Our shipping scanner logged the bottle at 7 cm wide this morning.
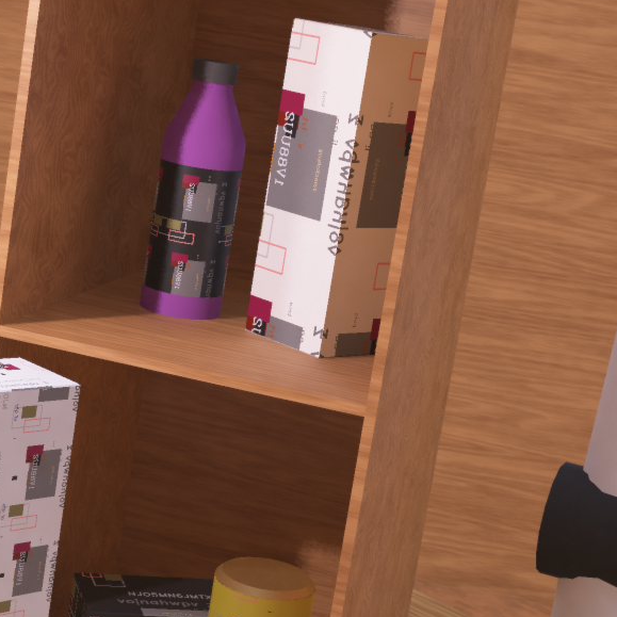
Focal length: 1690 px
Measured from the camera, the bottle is 143 cm away.
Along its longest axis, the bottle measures 22 cm.
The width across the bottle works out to 7 cm.
